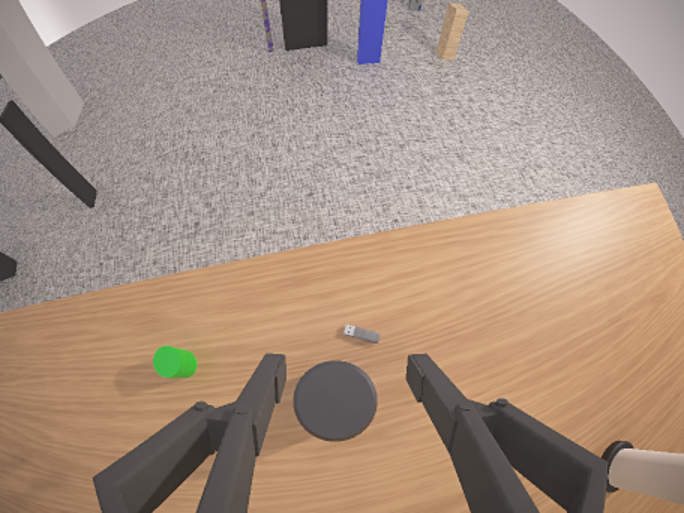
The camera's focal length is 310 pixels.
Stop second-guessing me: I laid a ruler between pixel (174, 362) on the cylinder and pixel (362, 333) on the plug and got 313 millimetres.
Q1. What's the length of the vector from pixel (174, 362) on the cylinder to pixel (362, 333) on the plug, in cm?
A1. 31.3

